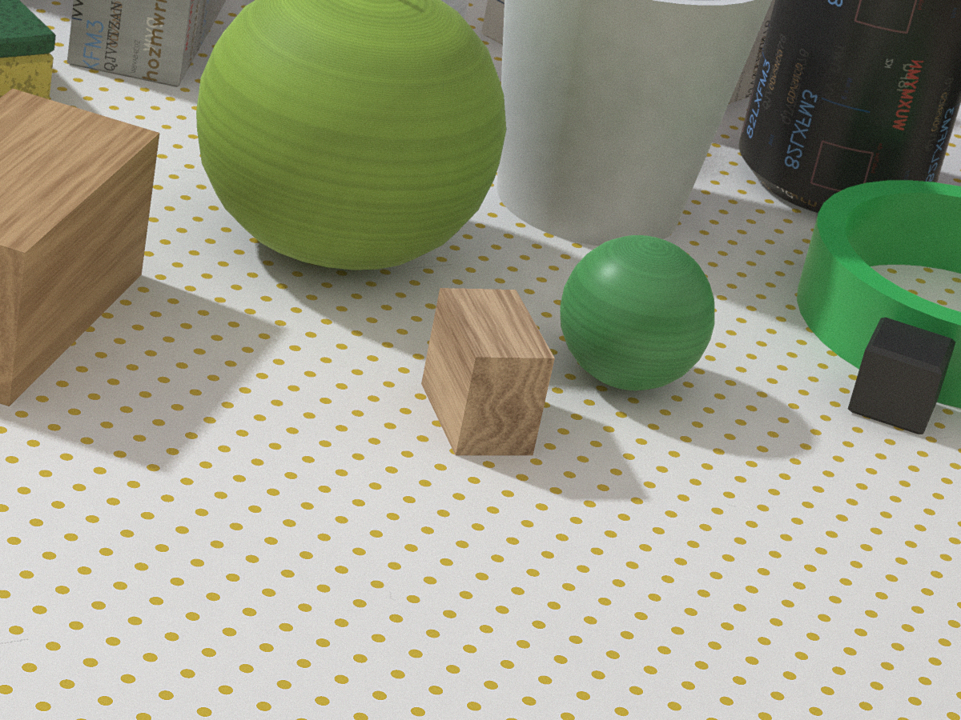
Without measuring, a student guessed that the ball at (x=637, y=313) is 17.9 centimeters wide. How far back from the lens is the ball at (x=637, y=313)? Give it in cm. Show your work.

Physical size ≈ 3.9 cm
Edge pixels: (560, 312), (714, 312)
Size in pixels = 714 − 560 = 154 px
Focal length ≈ 2530 px
Depth = focal length × physical size ÷ size in pixels = 2530 × 3.9 ÷ 154 = 64.1 cm
